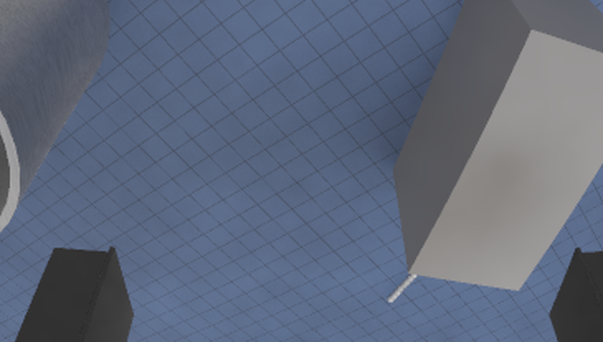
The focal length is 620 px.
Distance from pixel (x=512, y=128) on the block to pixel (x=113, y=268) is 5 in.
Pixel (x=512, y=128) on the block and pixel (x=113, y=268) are 5 in apart.
